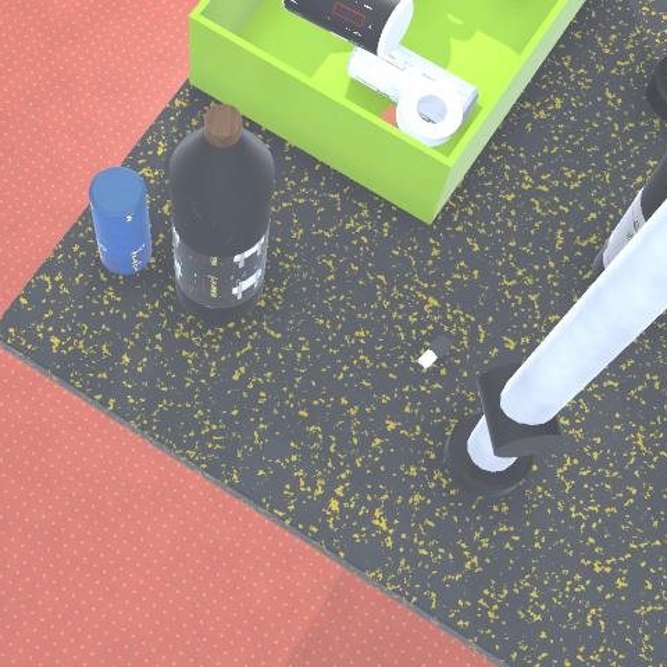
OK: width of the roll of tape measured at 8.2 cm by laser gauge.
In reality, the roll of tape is 8.2 cm wide.
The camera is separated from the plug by 160.6 cm.
